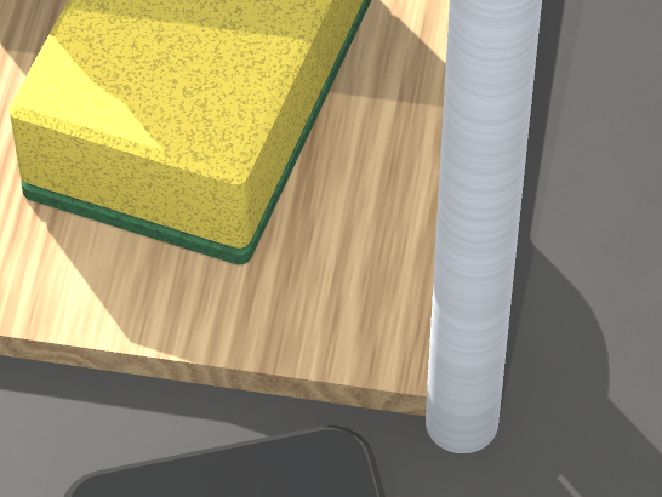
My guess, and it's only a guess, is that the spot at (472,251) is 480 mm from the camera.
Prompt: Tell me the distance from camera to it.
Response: About 530 mm from the camera.

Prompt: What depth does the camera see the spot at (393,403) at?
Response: I'd say 601 mm.

